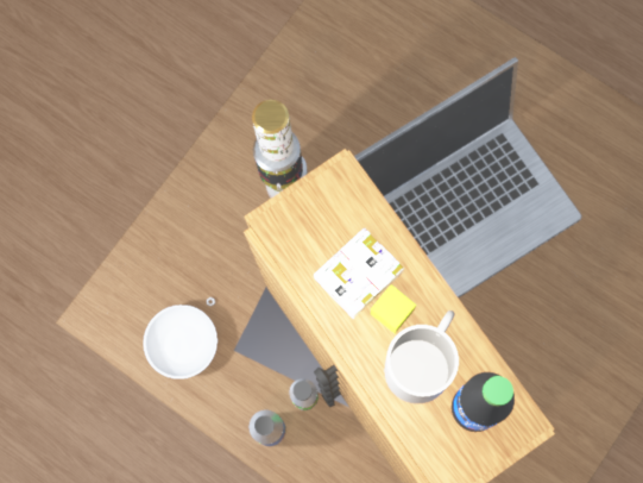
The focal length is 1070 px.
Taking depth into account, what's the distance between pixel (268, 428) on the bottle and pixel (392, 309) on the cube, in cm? 41 centimetres
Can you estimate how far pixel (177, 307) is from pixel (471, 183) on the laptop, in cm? 55 centimetres
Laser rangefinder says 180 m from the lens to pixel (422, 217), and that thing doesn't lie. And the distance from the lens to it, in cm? It looks closer to 184 centimetres, so I'd double-check that 180 m.
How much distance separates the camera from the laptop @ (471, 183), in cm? 185 centimetres
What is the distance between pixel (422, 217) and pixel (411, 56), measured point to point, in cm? 30 centimetres
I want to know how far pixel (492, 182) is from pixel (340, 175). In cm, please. 50 centimetres
